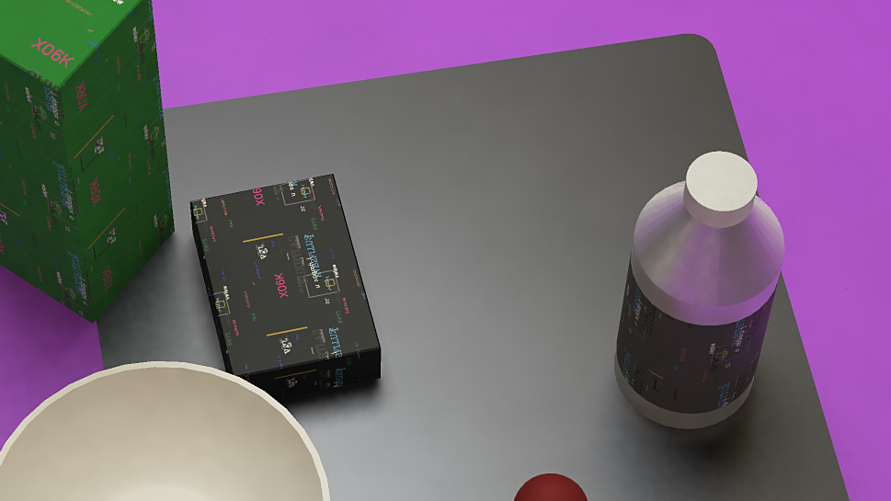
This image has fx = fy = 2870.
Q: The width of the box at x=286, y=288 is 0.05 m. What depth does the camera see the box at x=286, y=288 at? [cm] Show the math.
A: Physical size: about 5.0 cm (as stated)
Edge pixels: (210, 307), (360, 271)
Apparent size = sqrt((360 - 210)^2 + (307 - 271)^2) = 154 px
Distance from the camera = focal length * physical size / apparent size = 2870 * 5.0 / 154 = 93.2 cm
